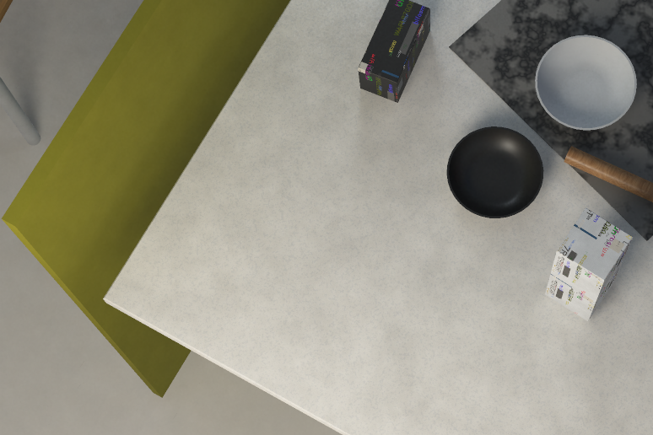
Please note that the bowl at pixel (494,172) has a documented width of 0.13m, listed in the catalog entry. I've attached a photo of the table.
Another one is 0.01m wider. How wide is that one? That comes to 0.14m.
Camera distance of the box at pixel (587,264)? 1.98m from the camera.
